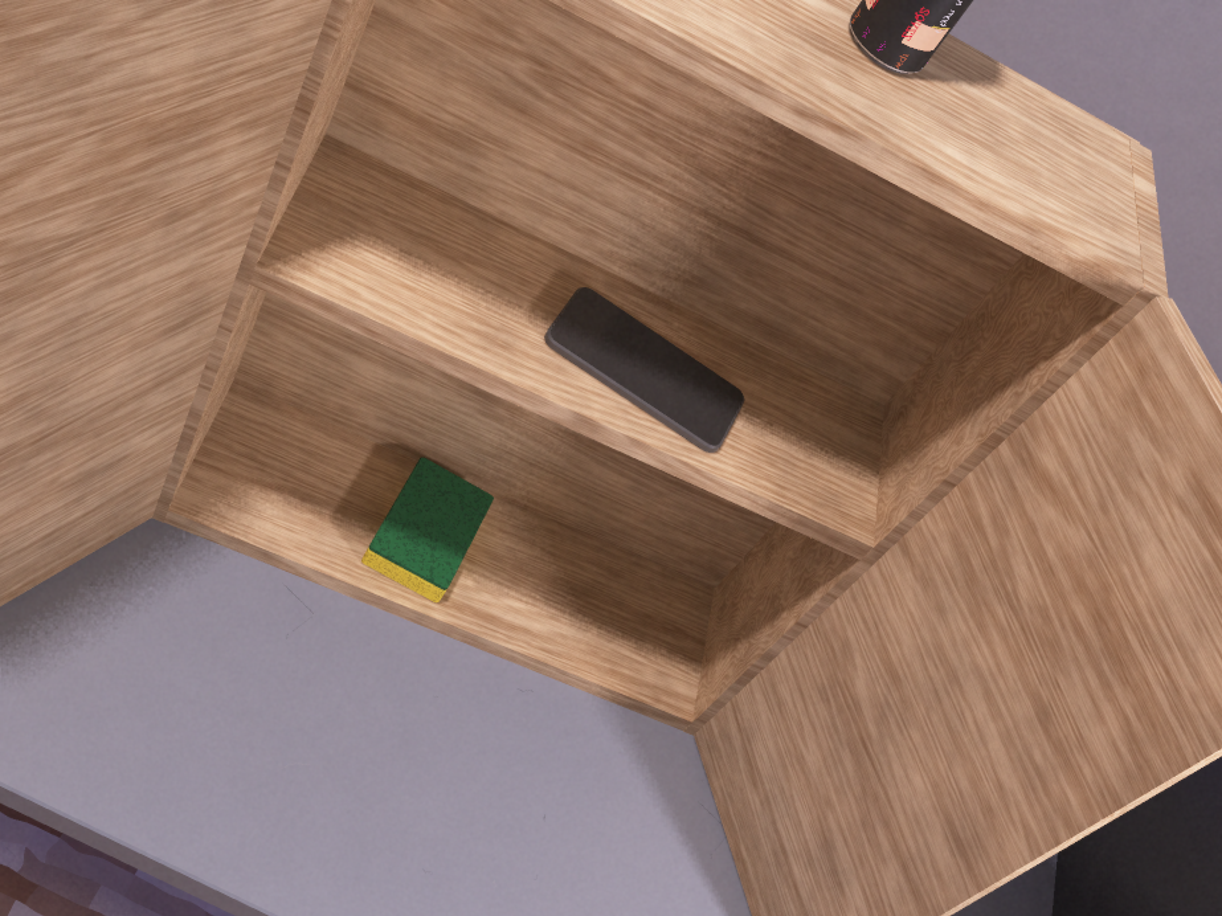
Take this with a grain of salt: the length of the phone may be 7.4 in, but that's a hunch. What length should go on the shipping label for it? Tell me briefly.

Looks like 5.8 in.

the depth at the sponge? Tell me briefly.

About 48.3 in.

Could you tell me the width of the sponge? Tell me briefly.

About 2.8 in.

